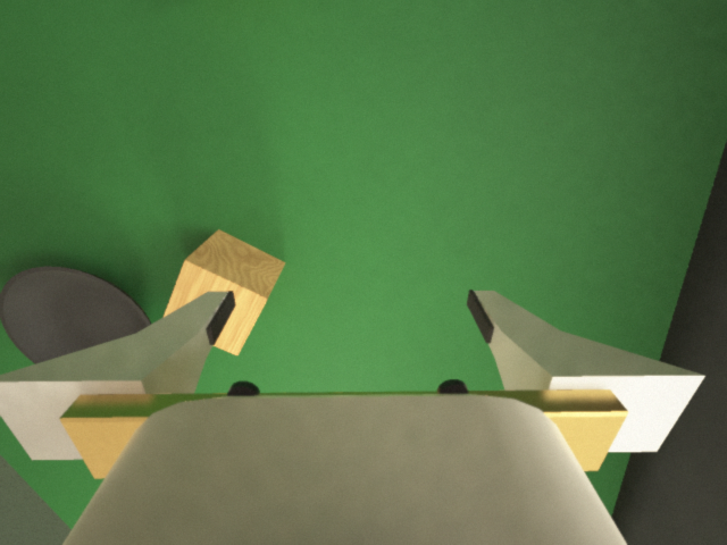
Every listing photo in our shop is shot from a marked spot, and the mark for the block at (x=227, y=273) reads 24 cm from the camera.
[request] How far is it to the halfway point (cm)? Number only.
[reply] 12
